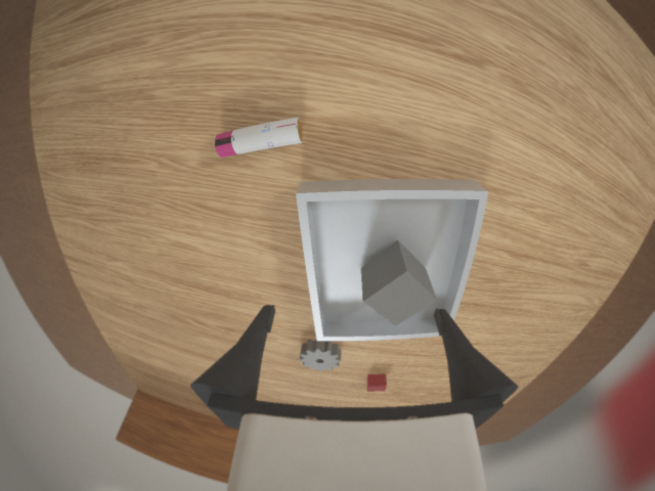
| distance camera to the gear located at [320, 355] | 339 mm. |
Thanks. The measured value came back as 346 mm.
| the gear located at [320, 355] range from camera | 346 mm. |
